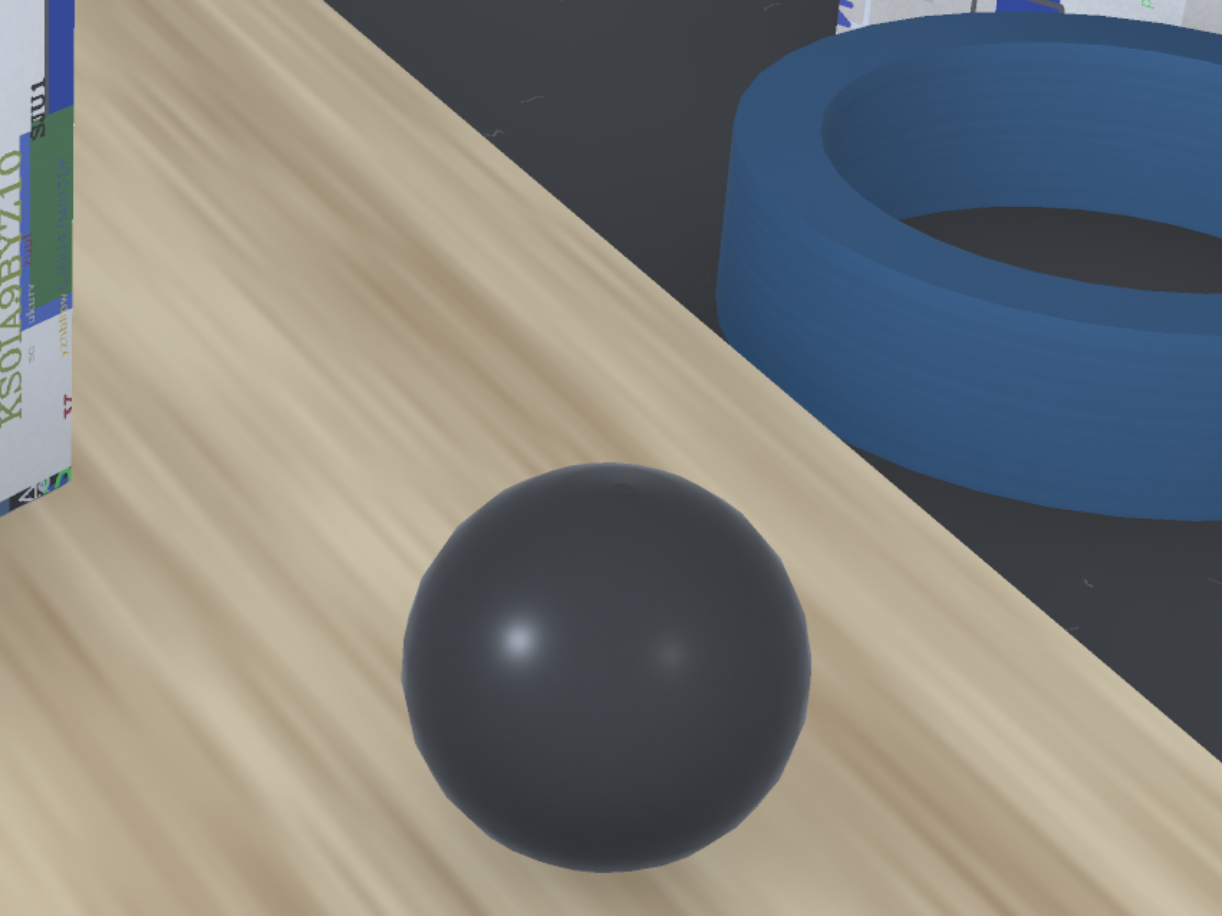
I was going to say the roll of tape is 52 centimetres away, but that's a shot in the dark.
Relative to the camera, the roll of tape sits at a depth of 41.5 centimetres.
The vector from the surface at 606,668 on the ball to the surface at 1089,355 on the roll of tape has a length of 12.1 centimetres.
